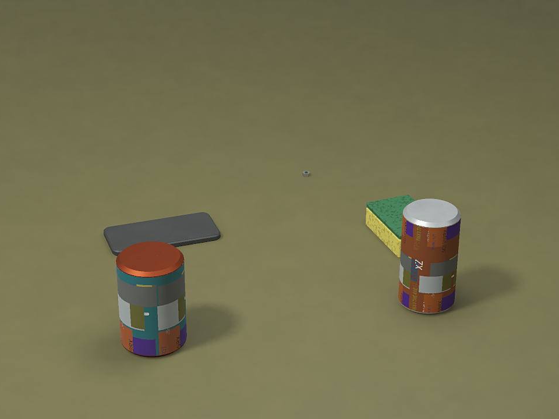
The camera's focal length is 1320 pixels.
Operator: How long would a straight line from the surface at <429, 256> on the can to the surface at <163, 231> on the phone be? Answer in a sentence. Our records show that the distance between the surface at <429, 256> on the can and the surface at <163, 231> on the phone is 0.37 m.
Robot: Measured in 3D, the distance from the surface at <429, 256> on the can to the surface at <163, 231> on the phone is 0.37 m.
